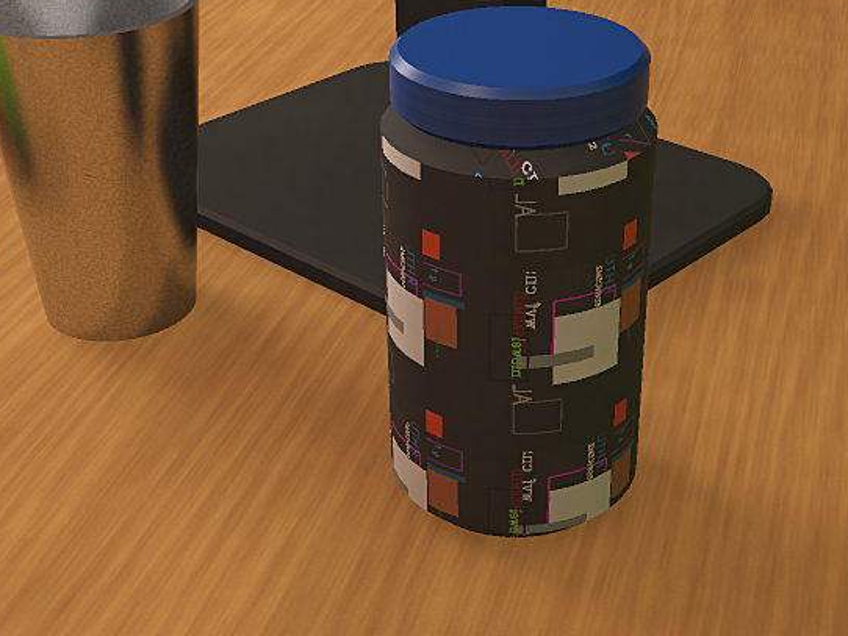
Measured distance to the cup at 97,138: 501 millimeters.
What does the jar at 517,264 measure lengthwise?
Approx. 159 millimeters.
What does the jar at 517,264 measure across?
Approx. 77 millimeters.
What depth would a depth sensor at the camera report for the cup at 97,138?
501 millimeters.
